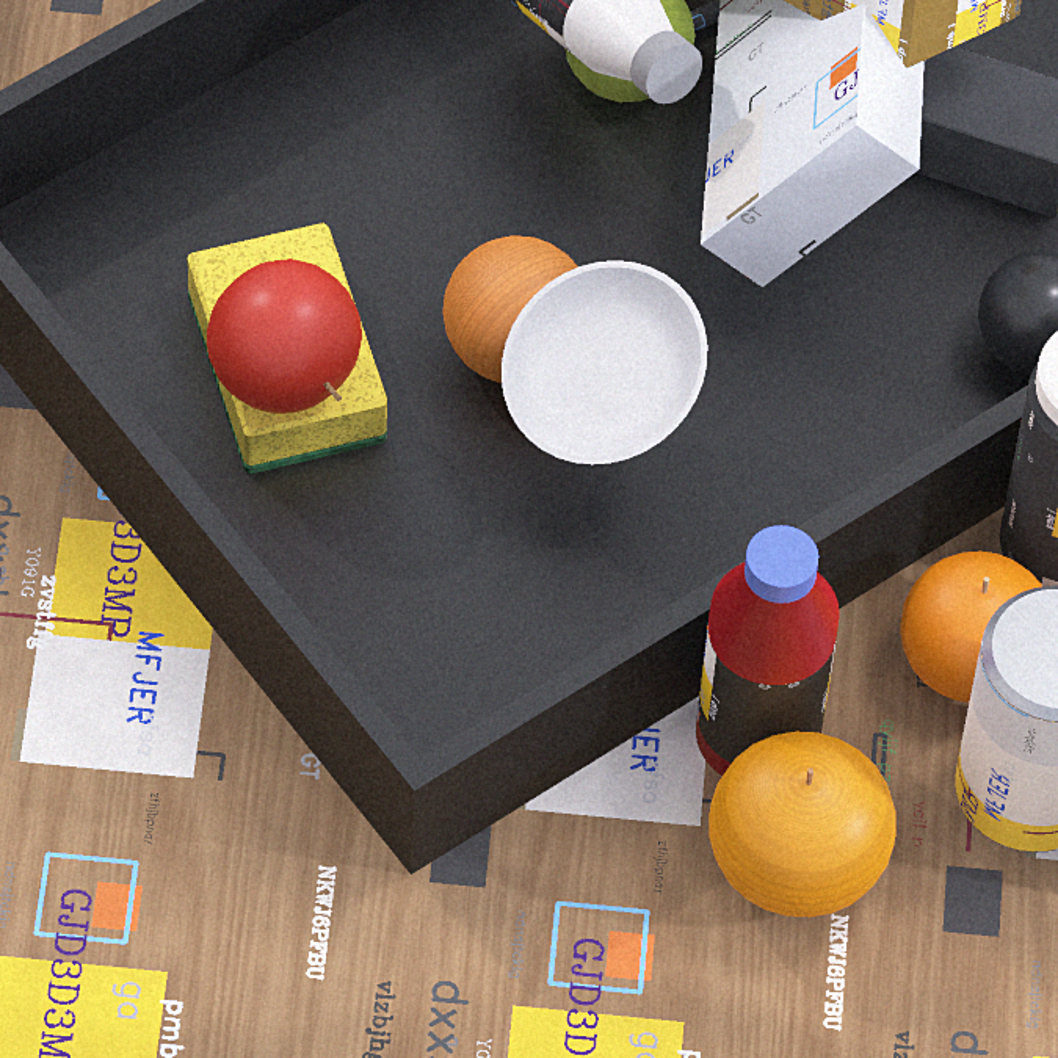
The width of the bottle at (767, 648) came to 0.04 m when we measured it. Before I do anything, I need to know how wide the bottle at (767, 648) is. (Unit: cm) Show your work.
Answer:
Actual size ≈ 4.0 cm, as given
So the width is 4.0 cm.
